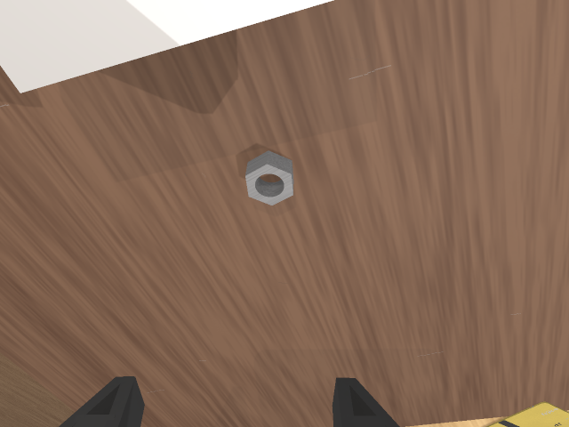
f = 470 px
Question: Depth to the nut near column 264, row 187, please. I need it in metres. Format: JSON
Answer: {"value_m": 0.173}

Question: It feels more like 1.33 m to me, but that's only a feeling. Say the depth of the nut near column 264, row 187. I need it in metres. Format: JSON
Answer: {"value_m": 0.173}

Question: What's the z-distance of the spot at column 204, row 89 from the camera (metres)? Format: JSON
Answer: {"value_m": 0.152}

